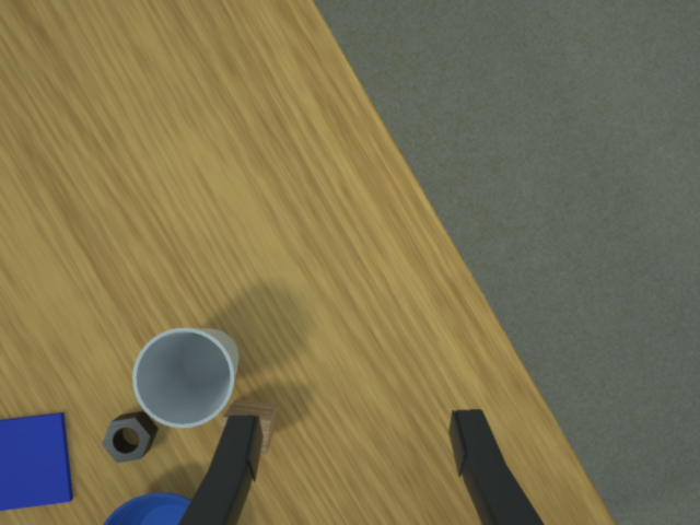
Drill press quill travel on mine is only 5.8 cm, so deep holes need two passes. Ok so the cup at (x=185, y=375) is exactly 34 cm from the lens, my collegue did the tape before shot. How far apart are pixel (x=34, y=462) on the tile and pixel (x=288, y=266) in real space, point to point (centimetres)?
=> 24.6
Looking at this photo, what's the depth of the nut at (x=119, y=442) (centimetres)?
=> 33.7
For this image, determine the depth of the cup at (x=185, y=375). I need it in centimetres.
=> 34
